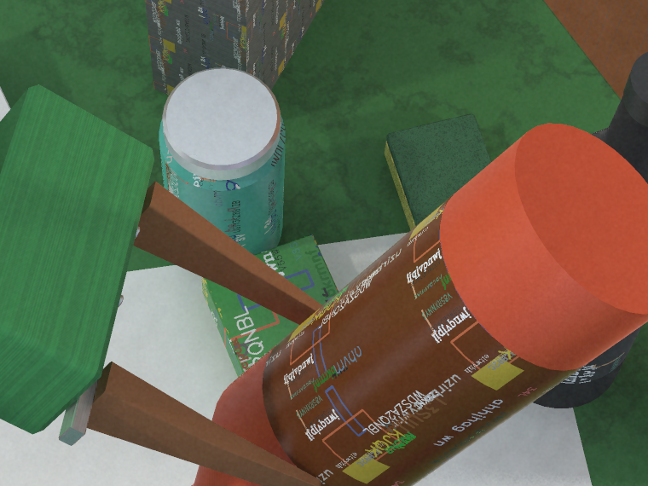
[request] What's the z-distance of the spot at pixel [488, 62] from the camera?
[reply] Around 1.105 meters.
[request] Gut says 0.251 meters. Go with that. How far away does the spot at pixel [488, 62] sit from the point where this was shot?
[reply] Around 1.105 meters.
